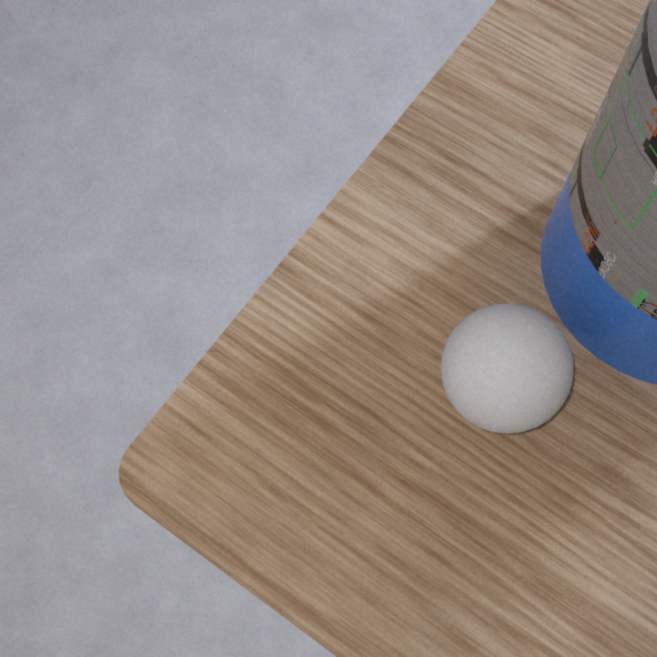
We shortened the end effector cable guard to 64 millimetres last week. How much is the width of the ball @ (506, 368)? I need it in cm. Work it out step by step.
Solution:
Depth: about 31.1 cm
Edges: (441, 368), (573, 368)
Size in the image = 573 - 441 = 132 px
Focal length: about 1050 px
Real size = depth * size in the image / focal length = 31.1 * 132 / 1050 = 3.9 cm
